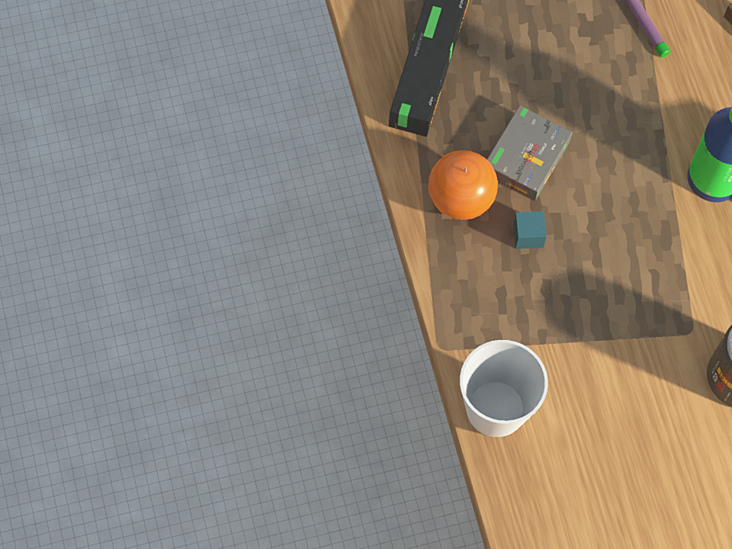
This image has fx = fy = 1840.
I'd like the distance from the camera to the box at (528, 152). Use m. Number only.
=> 2.07
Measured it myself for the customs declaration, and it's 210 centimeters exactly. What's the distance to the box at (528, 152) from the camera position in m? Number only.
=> 2.1
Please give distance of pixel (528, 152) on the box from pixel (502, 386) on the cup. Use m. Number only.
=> 0.28
